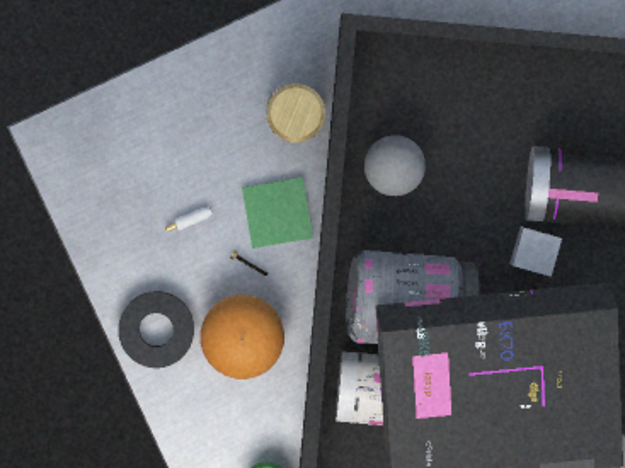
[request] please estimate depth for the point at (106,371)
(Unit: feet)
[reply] ~12.6 feet
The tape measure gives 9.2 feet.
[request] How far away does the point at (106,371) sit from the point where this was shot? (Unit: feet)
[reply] 9.2 feet
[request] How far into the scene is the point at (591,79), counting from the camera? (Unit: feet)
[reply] ~7.2 feet
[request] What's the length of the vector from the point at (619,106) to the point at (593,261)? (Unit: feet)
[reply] ~0.4 feet
